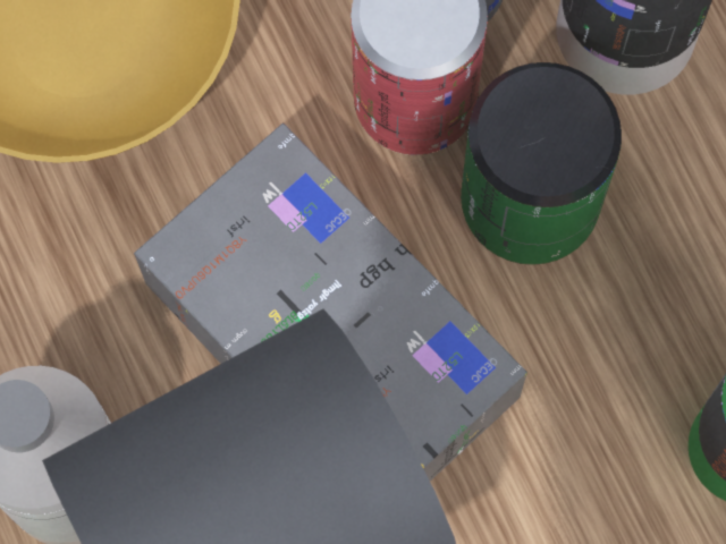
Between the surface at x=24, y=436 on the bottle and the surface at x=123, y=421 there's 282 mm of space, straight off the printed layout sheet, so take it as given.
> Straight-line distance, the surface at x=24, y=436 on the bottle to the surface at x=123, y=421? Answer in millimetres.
282
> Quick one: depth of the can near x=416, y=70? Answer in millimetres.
1043
